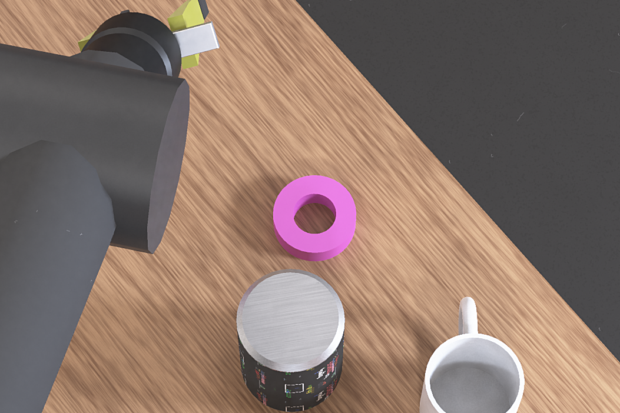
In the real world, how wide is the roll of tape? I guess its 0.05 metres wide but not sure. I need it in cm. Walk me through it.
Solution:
Depth ~ 152.6 cm
Edge pixels: (273, 218), (355, 218)
Apparent span = 355 - 273 = 82 px
Focal length ~ 2060 px
Physical span = depth * apparent span / focal length = 152.6 * 82 / 2060 = 6.1 cm
